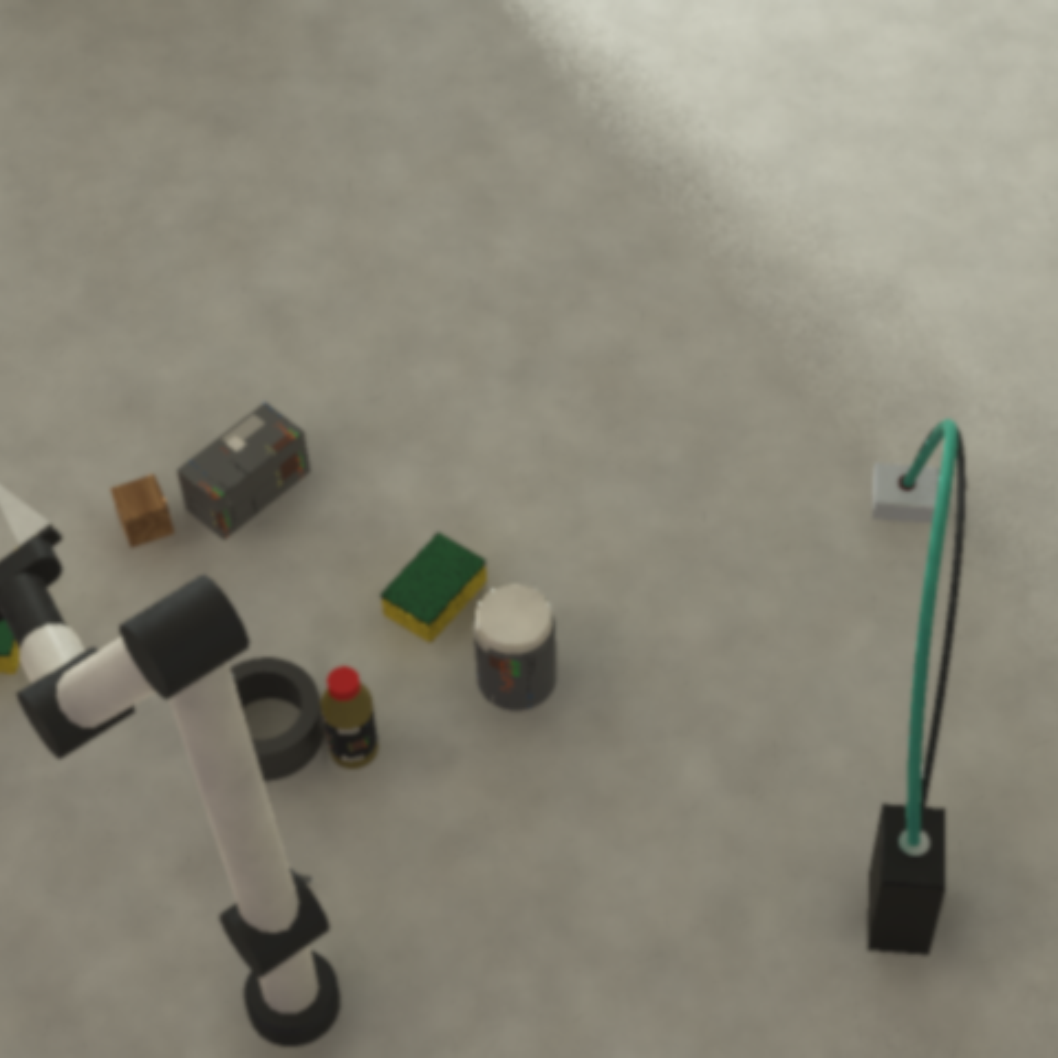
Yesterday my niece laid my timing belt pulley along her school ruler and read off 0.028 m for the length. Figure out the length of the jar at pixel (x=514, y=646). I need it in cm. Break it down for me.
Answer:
Depth ≈ 220.8 cm
Endpoints: (512, 585), (518, 708)
Apparent span = sqrt((518 - 512)^2 + (708 - 585)^2) = 123 px
Focal length ≈ 2330 px
Real span = depth * apparent span / focal length = 220.8 * 123 / 2330 = 11.7 cm
